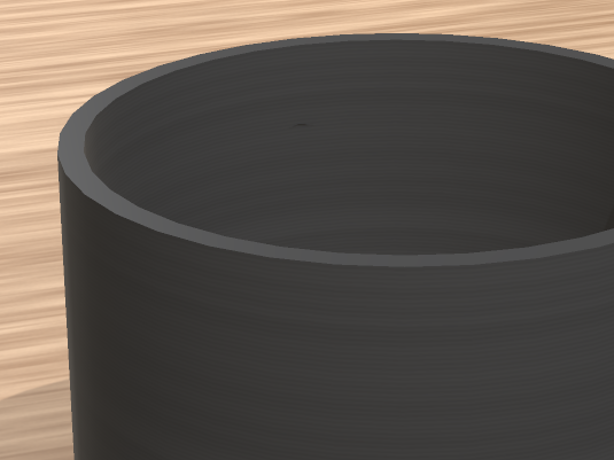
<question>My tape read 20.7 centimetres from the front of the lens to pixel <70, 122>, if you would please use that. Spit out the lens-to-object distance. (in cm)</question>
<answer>According to the information above, 20.7 centimeters.</answer>
